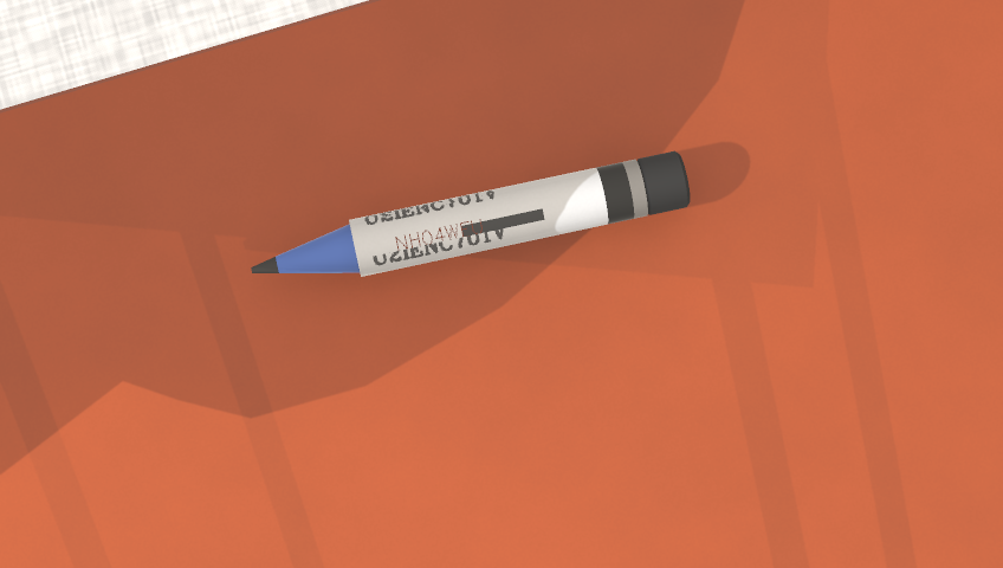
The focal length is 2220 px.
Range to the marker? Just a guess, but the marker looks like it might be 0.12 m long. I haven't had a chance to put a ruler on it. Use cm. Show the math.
Real span ≈ 12.9 cm
Edge pixels: (252, 270), (686, 178)
Span in pixels = √((686 - 252)² + (270 - 178)²) = 444 px
Depth = focal length × real span / span in pixels = 2220 × 12.9 / 444 = 64.5 cm
